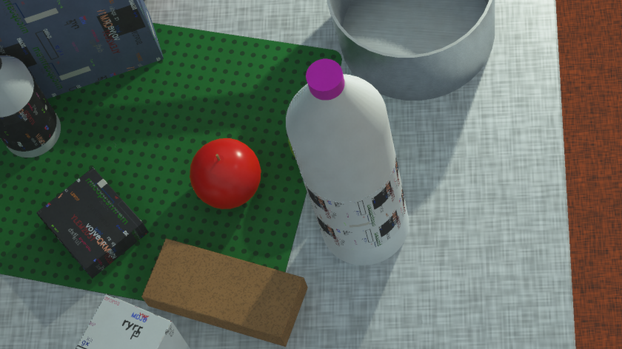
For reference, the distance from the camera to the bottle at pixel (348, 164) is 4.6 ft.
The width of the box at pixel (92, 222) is 0.3 ft.
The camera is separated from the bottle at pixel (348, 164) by 4.6 ft.
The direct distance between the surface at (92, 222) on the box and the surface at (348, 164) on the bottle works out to 1.3 ft.
